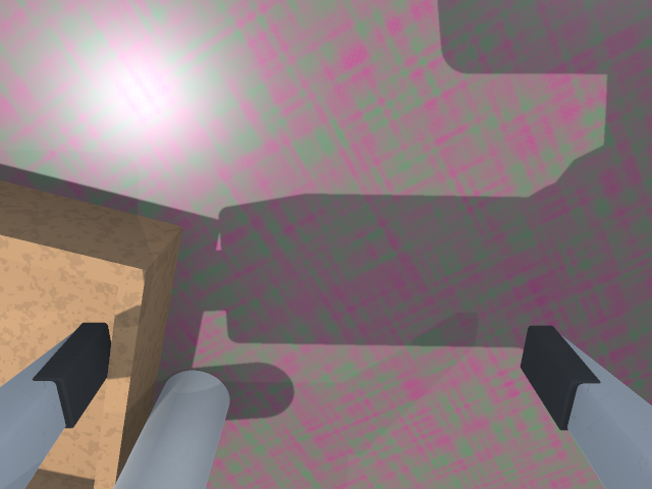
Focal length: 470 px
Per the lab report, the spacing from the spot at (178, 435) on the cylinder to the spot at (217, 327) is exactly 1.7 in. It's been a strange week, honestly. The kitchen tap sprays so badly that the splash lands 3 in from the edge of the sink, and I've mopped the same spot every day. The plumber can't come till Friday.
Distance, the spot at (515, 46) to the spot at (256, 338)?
Approx. 5.6 in.
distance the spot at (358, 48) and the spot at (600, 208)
Approx. 4.1 in.
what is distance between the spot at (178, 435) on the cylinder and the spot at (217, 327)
1.7 in.
